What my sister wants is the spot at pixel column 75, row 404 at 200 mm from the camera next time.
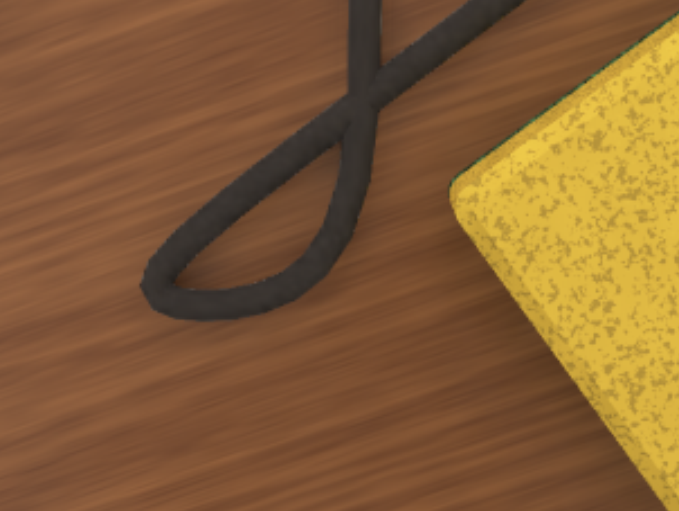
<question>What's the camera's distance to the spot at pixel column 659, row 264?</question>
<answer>approx. 112 mm</answer>
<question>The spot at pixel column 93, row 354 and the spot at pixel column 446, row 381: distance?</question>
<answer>approx. 51 mm</answer>
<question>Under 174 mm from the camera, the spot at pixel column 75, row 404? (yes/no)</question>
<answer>yes</answer>
